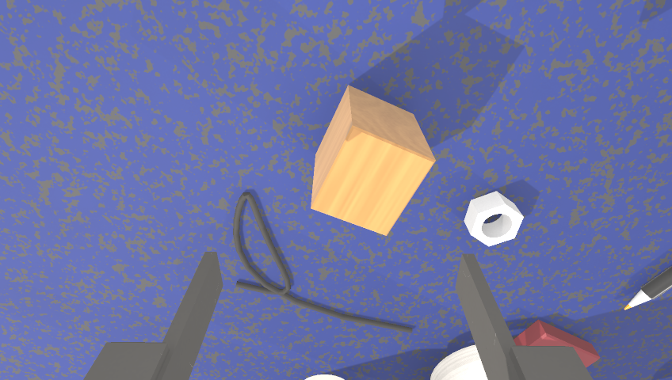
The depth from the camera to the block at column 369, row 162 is 15.2 centimetres.
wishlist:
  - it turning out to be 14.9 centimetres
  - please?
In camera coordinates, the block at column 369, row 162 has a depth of 15.2 centimetres.
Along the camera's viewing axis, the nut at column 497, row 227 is 22.7 centimetres out.
